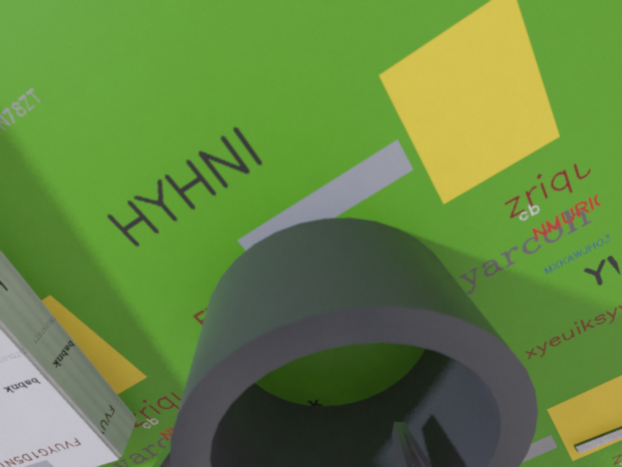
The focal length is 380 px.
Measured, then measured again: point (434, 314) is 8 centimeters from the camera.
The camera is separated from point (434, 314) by 8 centimeters.
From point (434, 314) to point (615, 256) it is 10 centimeters.
